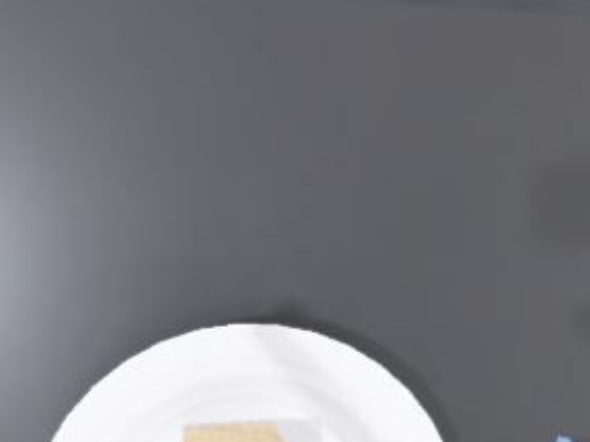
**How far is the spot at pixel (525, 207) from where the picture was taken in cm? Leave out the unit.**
25.8

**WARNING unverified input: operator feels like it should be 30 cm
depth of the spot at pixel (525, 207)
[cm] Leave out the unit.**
25.8

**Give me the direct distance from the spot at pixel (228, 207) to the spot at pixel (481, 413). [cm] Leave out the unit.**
12.4

